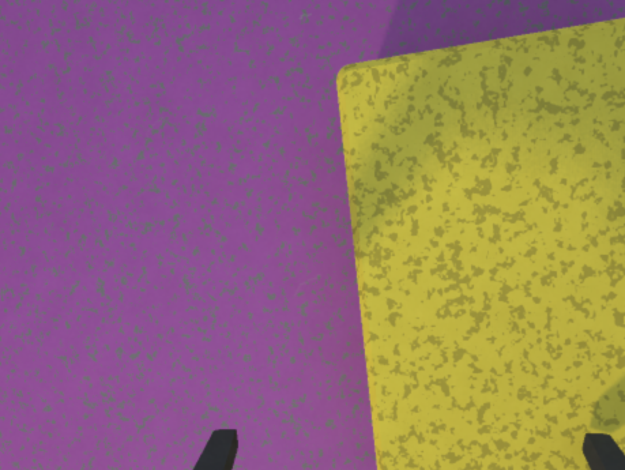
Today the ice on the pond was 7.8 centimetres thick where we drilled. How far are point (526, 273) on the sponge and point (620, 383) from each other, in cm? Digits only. 3.1
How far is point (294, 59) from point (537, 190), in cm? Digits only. 8.4
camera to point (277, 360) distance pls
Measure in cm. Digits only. 16.9
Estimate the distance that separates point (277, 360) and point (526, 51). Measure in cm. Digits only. 11.1
